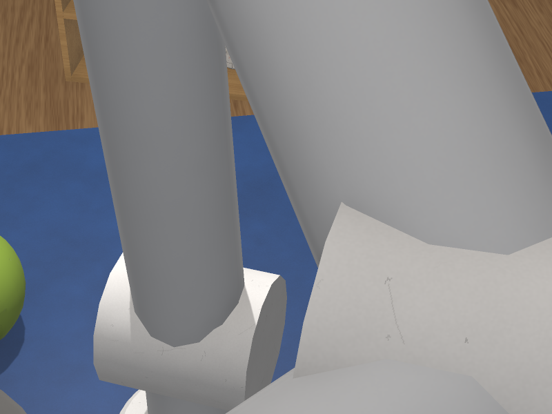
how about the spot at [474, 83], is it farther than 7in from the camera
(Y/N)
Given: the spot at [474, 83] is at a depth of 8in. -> Y
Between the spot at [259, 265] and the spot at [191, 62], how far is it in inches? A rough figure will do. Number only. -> 14
